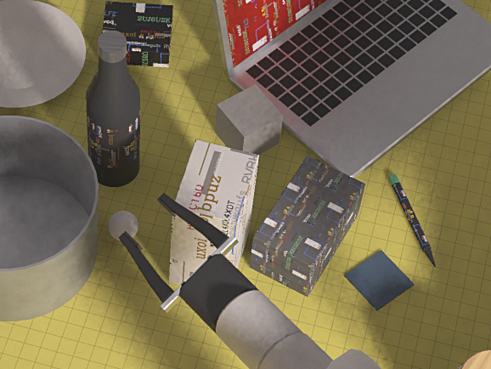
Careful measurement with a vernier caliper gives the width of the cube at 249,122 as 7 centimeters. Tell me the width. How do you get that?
Real size ≈ 7.0 cm, as given
So the width is 7.0 cm.
